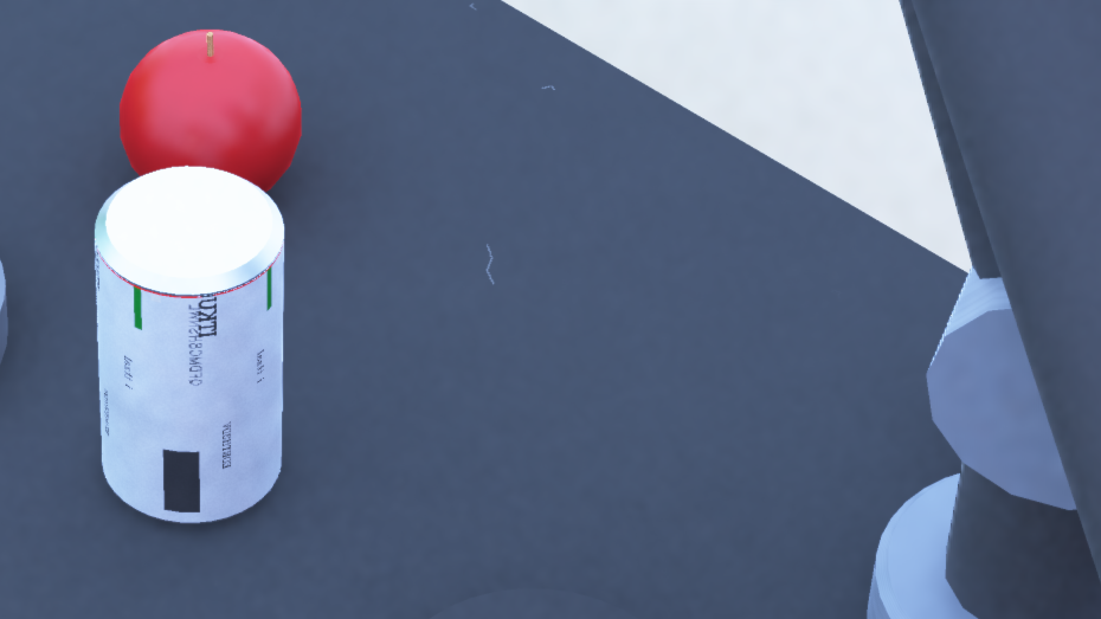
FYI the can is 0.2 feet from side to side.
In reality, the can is 0.2 feet wide.
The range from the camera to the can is 4.3 feet.
